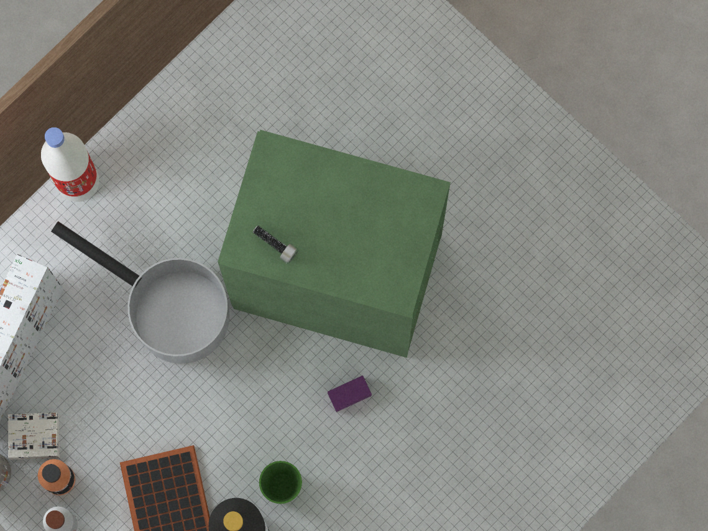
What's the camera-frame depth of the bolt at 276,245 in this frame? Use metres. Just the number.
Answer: 3.36
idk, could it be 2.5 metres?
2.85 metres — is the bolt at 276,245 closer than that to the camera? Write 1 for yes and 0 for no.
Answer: 0
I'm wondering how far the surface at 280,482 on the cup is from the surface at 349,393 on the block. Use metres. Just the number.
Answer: 0.19
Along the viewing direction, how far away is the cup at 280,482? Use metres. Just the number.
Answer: 3.69
